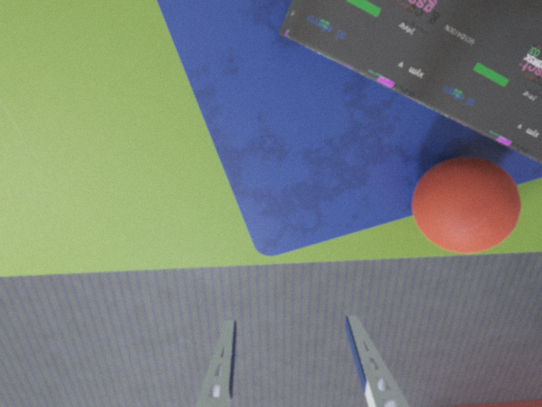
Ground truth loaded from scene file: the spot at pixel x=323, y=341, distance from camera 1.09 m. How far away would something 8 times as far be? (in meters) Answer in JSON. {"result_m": 8.72}
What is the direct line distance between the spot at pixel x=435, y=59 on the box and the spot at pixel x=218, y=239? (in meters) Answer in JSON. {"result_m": 0.14}
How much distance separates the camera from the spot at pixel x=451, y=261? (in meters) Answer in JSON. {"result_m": 0.99}
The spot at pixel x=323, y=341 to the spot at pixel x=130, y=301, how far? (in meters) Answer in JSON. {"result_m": 0.57}
